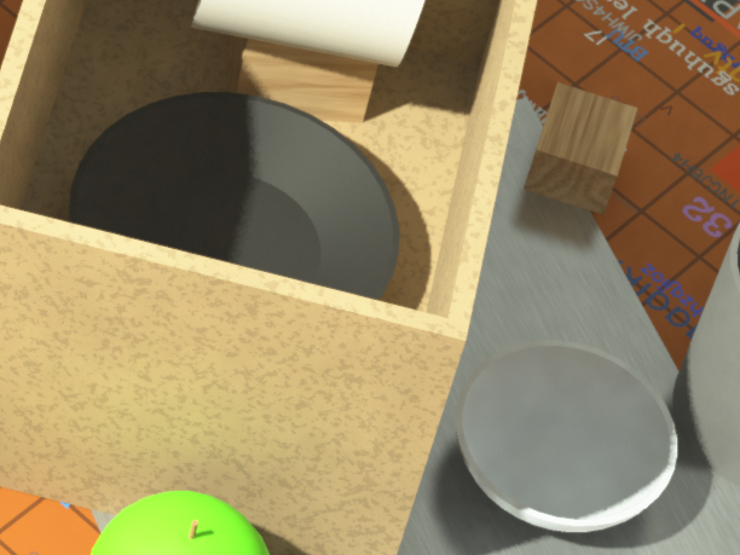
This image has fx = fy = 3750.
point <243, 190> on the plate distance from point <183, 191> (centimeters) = 3
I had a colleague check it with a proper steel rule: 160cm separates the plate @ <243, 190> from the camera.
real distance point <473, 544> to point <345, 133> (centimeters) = 21
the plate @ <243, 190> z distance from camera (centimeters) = 160
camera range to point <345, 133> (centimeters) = 164
